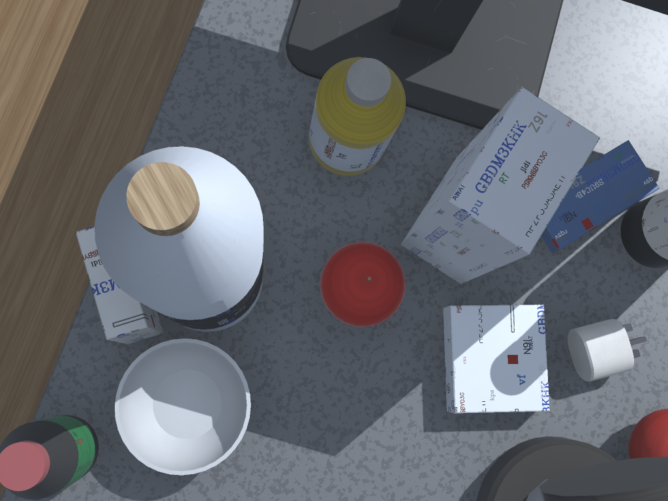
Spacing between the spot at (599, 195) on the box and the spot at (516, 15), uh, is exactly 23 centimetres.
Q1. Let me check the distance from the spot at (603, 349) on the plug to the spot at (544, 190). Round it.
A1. 26 centimetres

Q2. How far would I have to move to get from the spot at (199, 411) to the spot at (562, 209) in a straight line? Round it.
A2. 45 centimetres

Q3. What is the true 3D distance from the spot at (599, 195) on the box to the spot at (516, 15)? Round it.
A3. 23 centimetres

